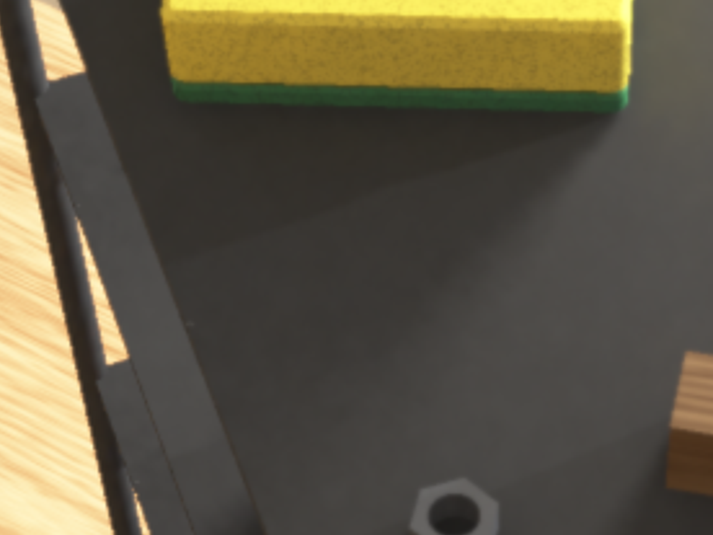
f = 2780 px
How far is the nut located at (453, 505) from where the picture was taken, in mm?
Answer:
558 millimeters or so.
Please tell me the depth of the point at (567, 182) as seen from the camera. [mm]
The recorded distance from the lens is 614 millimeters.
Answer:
You said it's 614 millimeters.
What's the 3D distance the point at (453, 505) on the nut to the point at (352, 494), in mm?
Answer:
22 millimeters
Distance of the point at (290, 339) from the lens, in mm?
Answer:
It's 591 millimeters away.
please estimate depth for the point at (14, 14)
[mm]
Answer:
It's 800 millimeters away.
